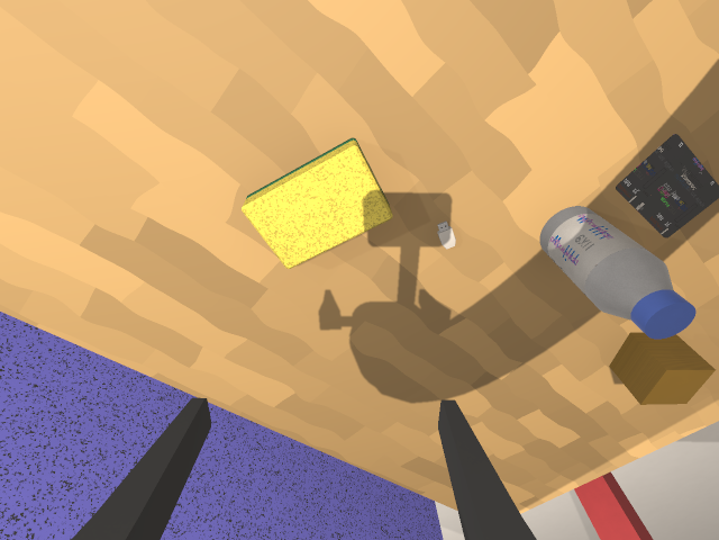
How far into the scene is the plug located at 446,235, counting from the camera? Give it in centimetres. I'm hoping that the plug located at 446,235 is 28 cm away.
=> 31.5
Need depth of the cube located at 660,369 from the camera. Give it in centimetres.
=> 36.8
